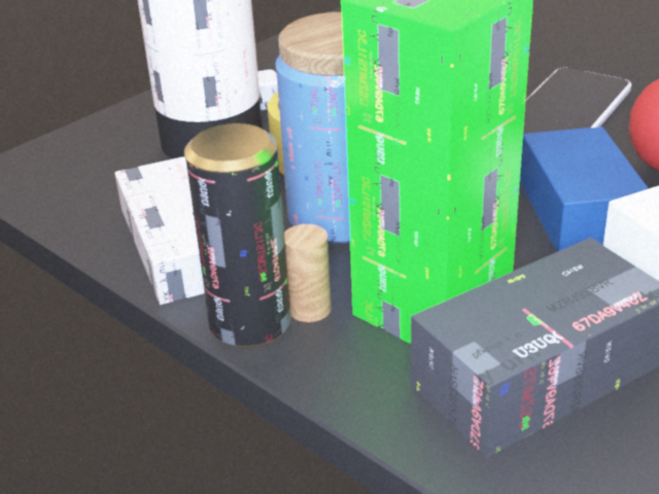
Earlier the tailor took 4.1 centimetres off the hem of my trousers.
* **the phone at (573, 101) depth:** 87.1 centimetres
